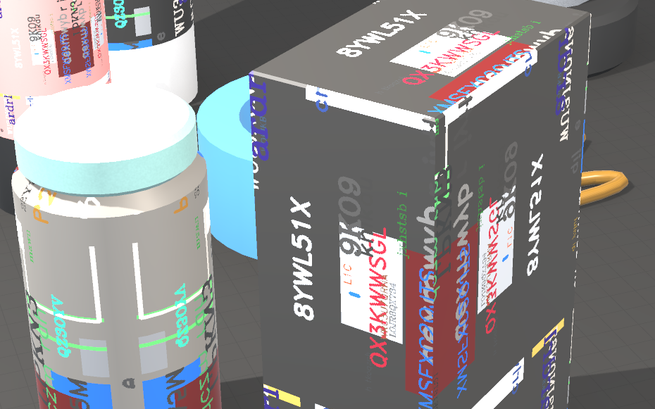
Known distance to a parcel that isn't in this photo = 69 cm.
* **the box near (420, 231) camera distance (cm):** 44.3
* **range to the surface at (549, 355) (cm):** 53.5
